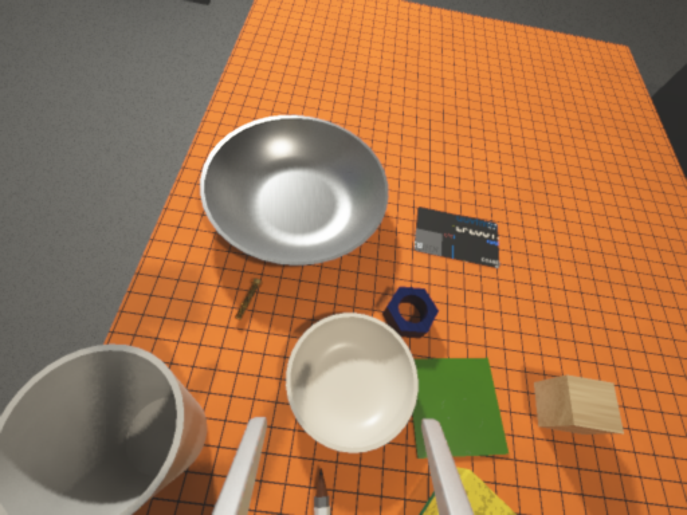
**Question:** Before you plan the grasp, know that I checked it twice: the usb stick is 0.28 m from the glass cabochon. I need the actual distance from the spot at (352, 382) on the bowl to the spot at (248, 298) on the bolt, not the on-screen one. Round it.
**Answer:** 0.11 m.

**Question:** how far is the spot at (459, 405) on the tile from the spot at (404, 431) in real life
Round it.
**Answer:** 0.05 m.

